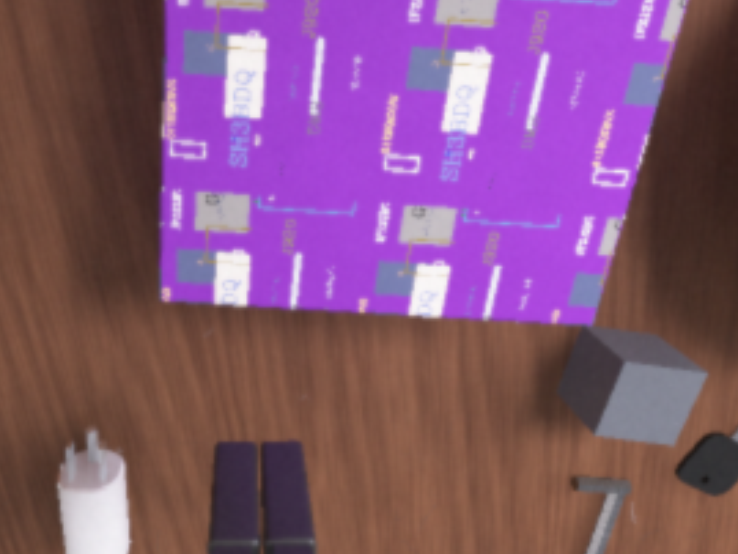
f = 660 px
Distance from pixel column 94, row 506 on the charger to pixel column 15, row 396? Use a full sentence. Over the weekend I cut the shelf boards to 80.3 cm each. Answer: Measured point to point, pixel column 94, row 506 on the charger and pixel column 15, row 396 are 5.6 cm apart.
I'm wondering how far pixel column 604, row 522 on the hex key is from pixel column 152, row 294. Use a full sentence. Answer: Between pixel column 604, row 522 on the hex key and pixel column 152, row 294, the distance is 22.4 cm.
